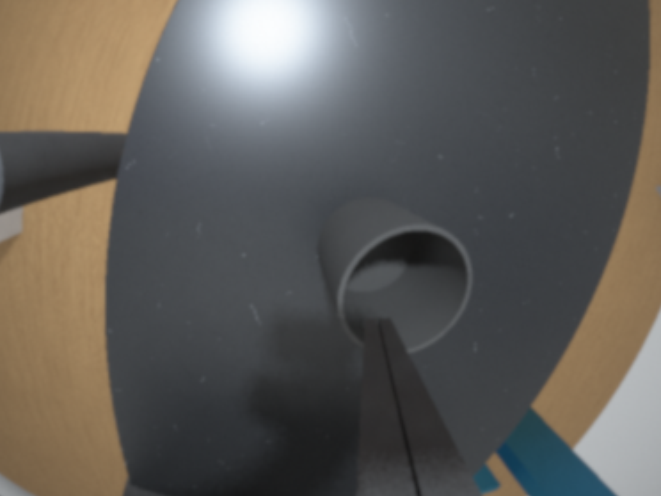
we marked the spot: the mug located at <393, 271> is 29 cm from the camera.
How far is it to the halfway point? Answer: 14.5 cm.
